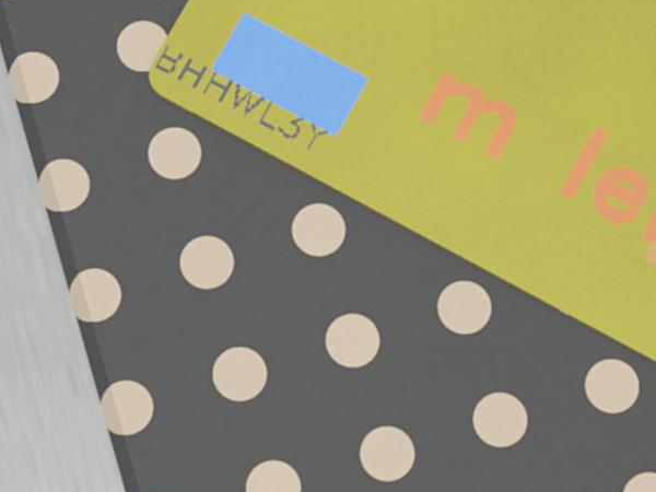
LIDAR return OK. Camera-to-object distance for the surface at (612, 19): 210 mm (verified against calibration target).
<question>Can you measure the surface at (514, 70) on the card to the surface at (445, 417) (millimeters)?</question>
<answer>35</answer>
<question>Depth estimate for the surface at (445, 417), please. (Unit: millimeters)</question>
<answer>203</answer>
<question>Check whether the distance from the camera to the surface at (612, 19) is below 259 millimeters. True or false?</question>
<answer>true</answer>
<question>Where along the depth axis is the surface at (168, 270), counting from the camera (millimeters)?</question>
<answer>205</answer>
